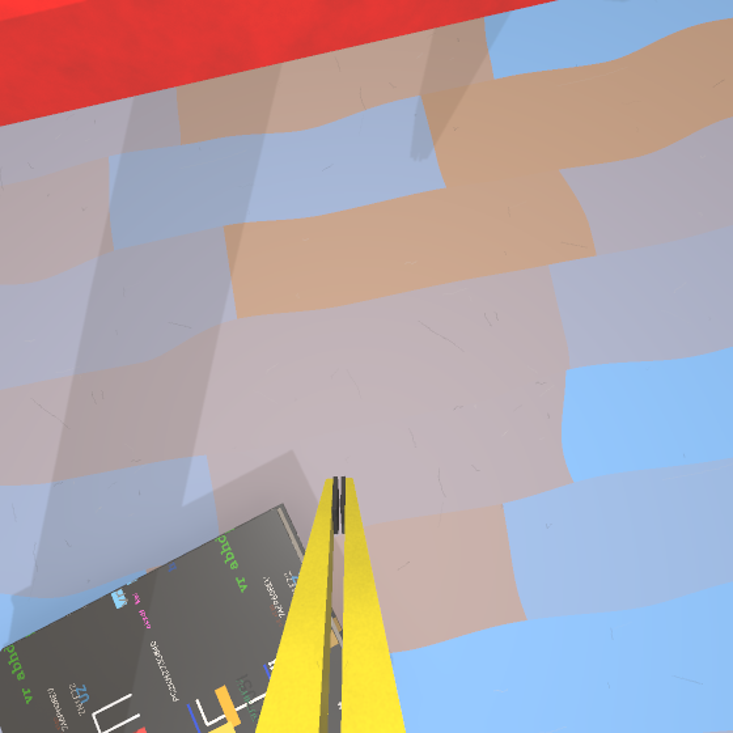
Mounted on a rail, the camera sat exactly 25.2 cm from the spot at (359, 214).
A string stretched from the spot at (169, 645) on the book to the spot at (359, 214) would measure 24.7 cm.
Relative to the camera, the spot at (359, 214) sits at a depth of 25.2 cm.
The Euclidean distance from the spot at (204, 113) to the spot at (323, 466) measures 22.3 cm.
